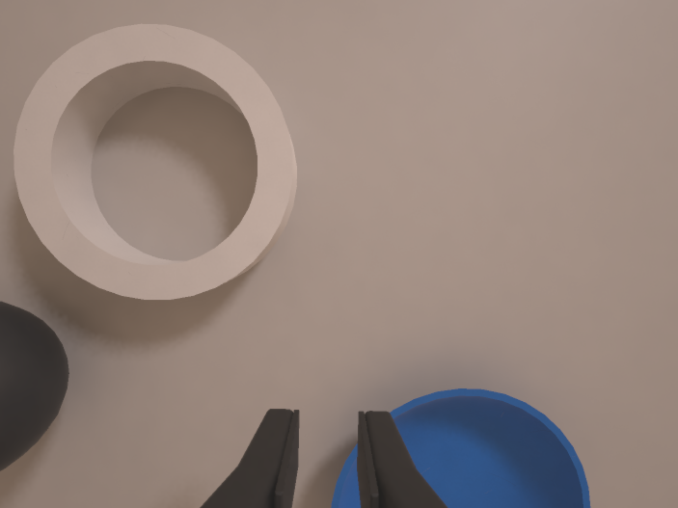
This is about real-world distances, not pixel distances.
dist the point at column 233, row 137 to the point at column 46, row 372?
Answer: 11.4 cm
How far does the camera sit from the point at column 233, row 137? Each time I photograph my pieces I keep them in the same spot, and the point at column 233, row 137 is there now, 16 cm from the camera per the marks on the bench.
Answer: 16 cm
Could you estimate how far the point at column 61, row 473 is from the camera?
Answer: 16.4 cm
